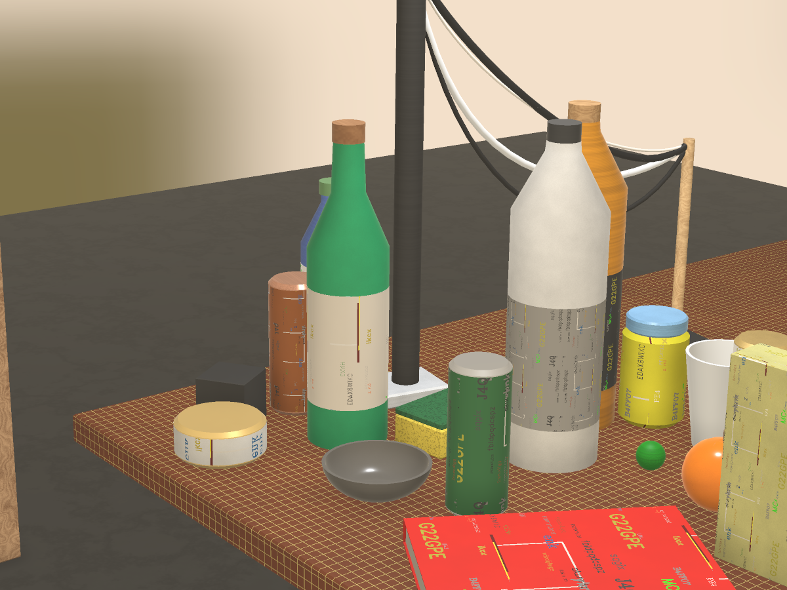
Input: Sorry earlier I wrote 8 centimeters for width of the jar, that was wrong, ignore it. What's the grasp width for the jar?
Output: 6 centimeters
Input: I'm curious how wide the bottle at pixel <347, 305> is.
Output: 7 centimeters
